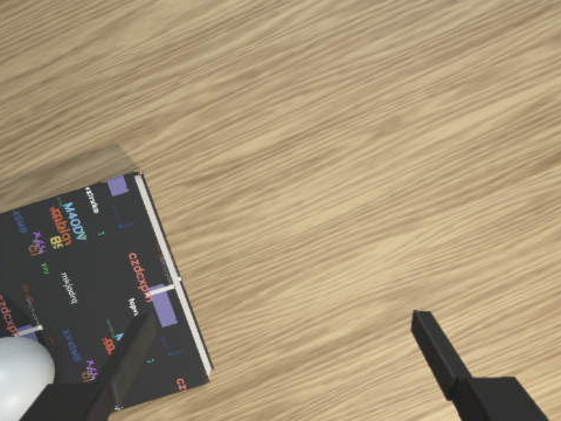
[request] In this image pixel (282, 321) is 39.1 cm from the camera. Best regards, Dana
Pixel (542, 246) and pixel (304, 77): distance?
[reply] 31.2 cm
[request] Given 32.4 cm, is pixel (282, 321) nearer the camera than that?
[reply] No
